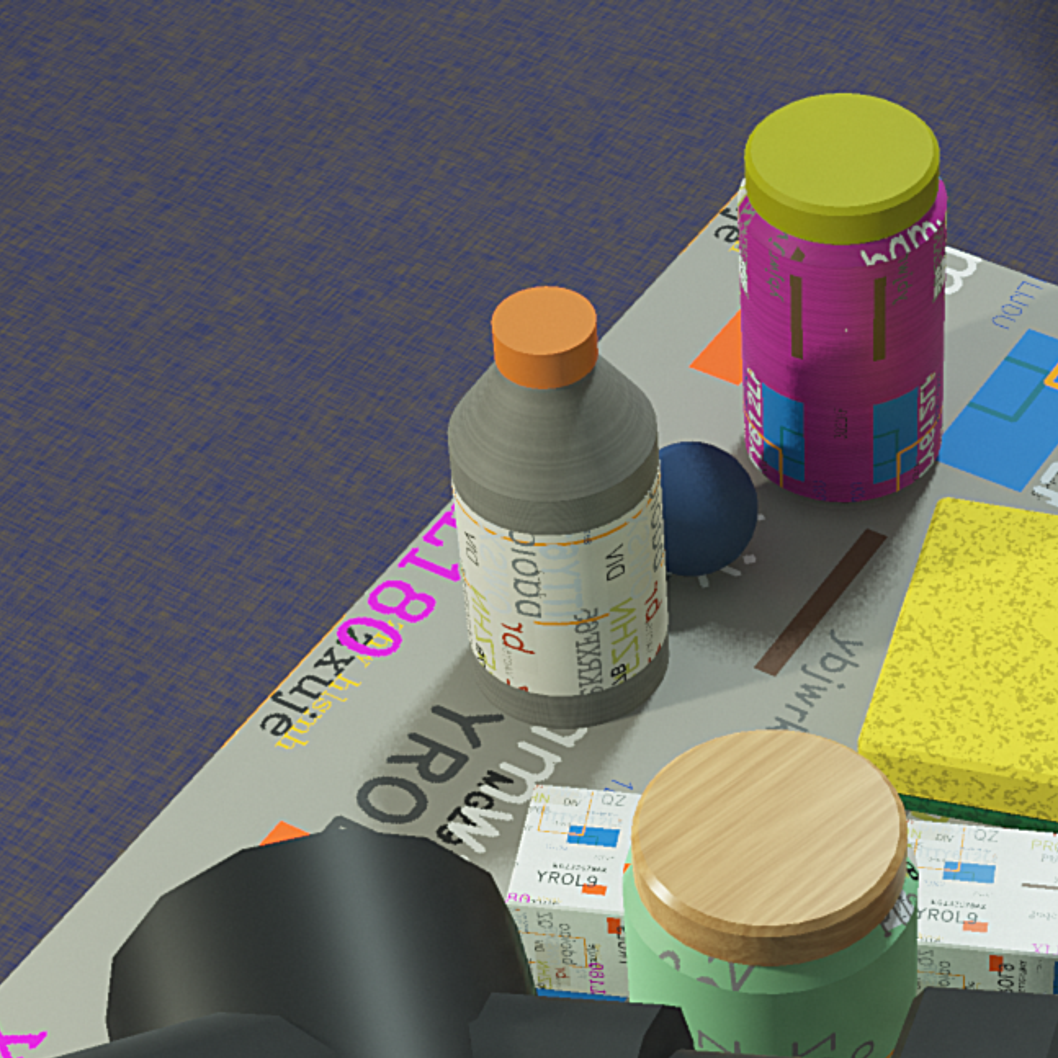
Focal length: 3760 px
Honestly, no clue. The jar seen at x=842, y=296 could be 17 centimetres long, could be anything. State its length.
Approximately 13.2 centimetres
